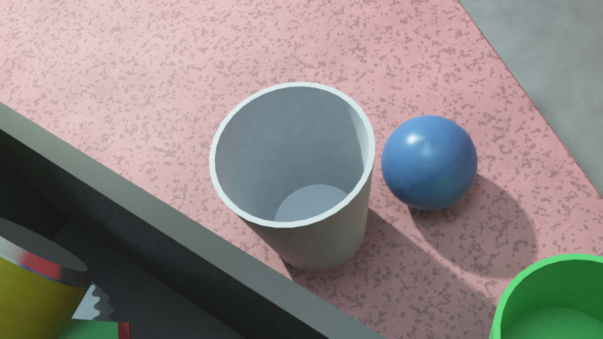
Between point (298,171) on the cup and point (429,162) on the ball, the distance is 8.8 cm.
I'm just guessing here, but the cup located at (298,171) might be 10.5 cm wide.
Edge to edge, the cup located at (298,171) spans 9.9 cm.
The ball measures 5.5 cm across.
